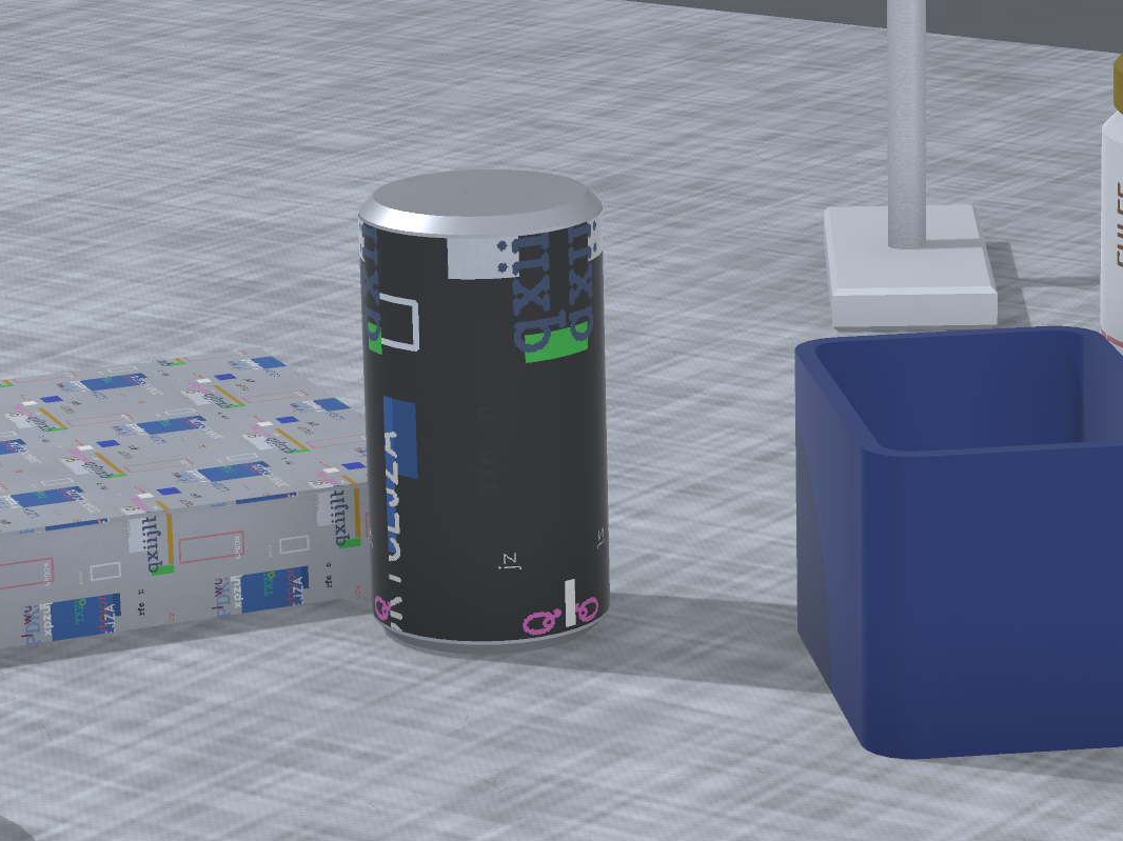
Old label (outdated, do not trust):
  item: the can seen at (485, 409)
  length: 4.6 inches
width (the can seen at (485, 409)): 2.6 inches
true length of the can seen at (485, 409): 5.2 inches
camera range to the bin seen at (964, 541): 46.3 inches
